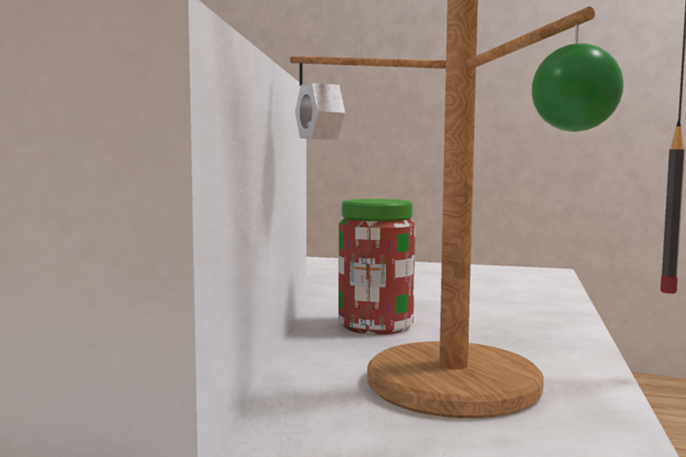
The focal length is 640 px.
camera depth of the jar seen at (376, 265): 52.9cm
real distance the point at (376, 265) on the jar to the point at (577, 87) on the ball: 26.6cm
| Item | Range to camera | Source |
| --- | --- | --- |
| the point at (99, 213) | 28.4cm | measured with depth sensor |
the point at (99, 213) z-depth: 28.4cm
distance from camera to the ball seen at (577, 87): 29.5cm
